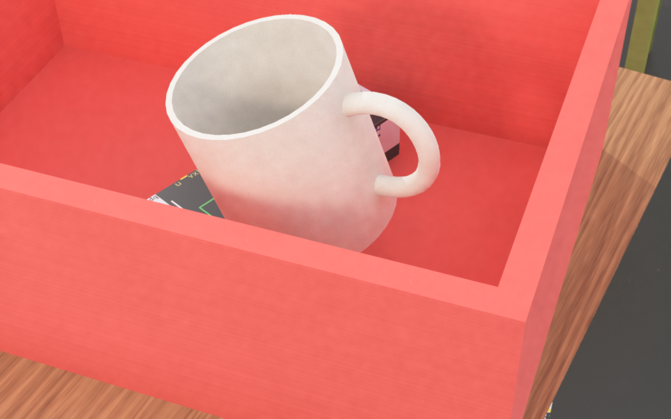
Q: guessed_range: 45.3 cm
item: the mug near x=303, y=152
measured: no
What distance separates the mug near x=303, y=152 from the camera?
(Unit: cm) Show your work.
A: Physical size ≈ 12.3 cm
Edge pixels: (204, 45), (383, 229)
Apparent size = √((383 - 204)² + (229 - 45)²) = 257 px
Focal length ≈ 1090 px
Distance from the camera = focal length · physical size / apparent size = 1090 · 12.3 / 257 = 52.2 cm
